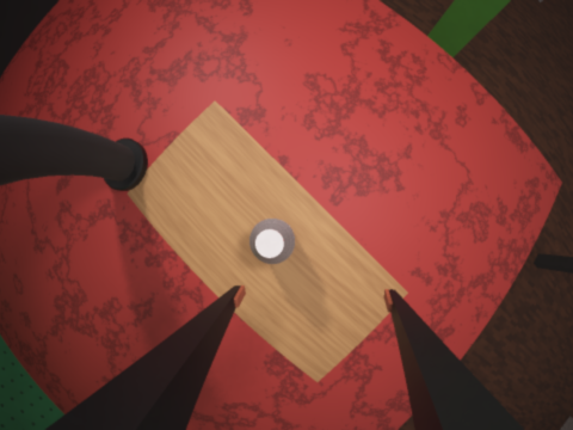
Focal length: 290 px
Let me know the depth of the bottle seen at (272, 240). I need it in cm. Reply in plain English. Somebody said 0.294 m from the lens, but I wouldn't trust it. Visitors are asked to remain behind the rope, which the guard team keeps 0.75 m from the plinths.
The bottle seen at (272, 240) is at a depth of 31 cm.
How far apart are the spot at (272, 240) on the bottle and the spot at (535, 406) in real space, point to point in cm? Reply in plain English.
In the real scene, the spot at (272, 240) on the bottle and the spot at (535, 406) are separated by 252.4 cm, point to point.
